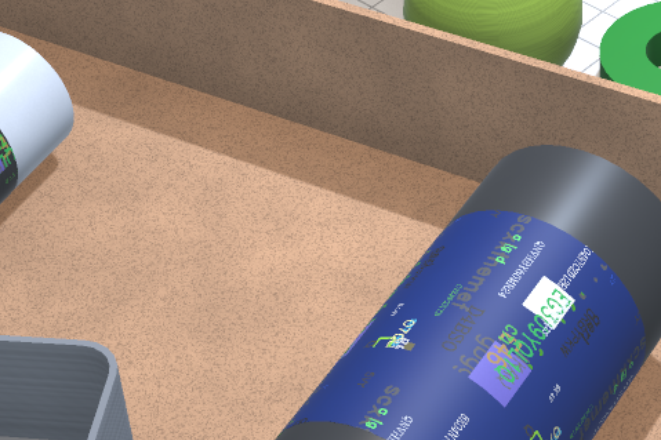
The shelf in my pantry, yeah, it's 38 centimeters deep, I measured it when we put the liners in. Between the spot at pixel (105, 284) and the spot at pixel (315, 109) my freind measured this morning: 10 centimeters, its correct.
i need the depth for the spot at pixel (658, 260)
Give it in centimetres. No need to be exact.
69

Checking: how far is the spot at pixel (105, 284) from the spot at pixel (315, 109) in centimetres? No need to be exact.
10

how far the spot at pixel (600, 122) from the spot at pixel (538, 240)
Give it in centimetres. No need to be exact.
9

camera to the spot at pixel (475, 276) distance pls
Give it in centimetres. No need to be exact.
67

